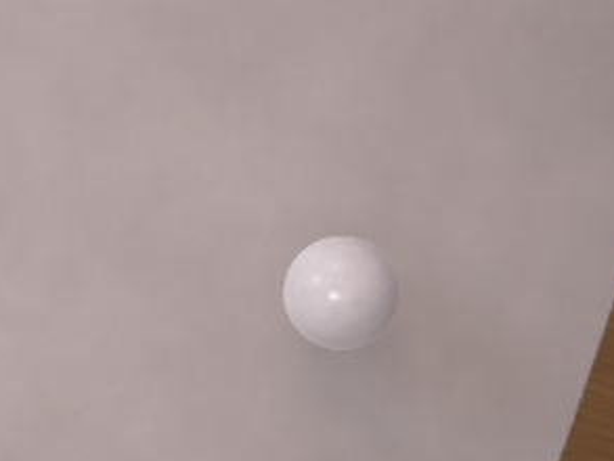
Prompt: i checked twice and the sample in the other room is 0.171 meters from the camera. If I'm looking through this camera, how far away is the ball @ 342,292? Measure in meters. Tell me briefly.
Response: 0.411 meters, roughly.

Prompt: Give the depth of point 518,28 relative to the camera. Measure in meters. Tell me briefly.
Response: Somewhere near 0.478 meters.

